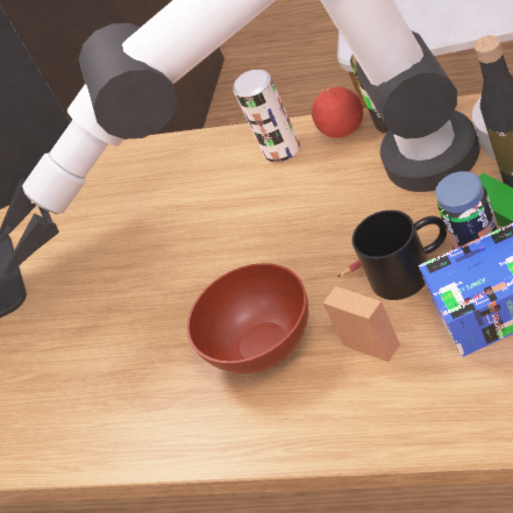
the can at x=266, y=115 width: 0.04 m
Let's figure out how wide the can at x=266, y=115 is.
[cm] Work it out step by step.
Physical span: about 4.0 cm, as given
Answer: 4.0 cm
